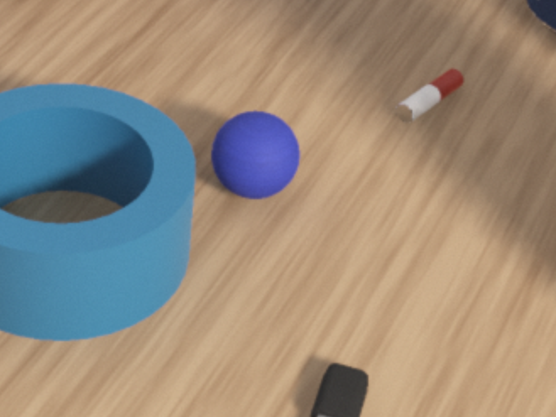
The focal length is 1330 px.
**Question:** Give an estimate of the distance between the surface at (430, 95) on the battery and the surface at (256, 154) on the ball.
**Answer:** Roughly 124 millimeters

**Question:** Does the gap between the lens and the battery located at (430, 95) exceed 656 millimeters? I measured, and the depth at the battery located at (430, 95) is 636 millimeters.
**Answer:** No

